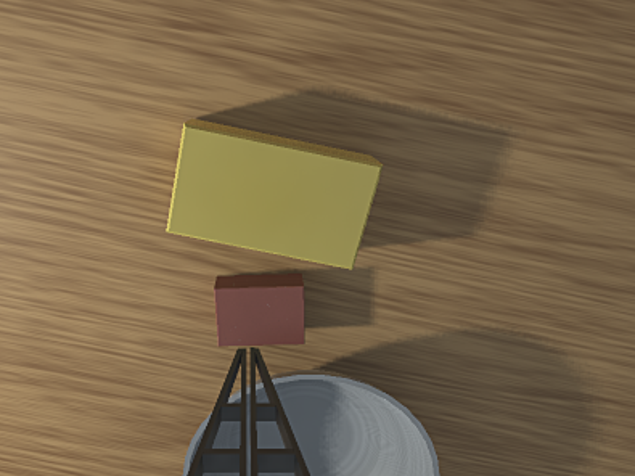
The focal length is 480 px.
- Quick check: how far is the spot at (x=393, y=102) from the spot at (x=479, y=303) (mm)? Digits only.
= 127
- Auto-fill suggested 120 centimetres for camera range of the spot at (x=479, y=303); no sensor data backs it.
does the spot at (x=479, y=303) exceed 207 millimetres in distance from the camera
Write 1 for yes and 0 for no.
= 1
